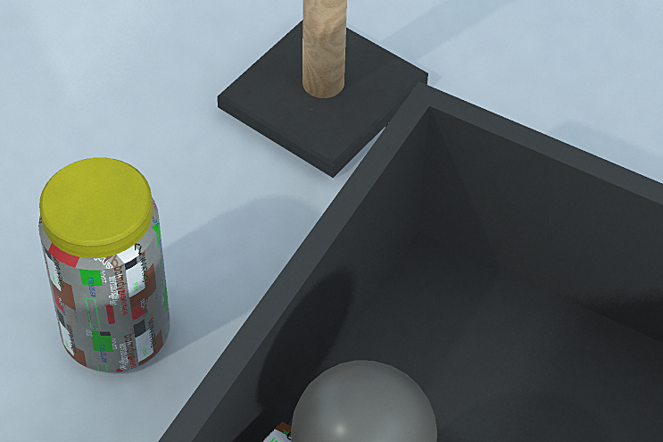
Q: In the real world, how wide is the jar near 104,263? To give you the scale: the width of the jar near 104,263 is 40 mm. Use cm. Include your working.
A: True size ≈ 4.0 cm, as given
So the width is 4.0 cm.
